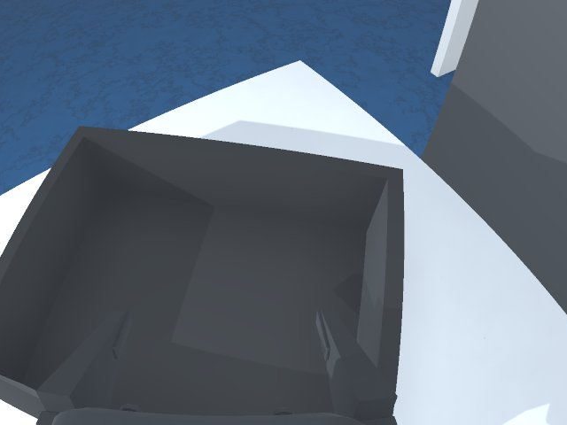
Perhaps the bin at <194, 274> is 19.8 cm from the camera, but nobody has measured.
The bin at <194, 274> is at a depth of 19.7 cm.
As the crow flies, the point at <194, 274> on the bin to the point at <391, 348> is 11 cm.
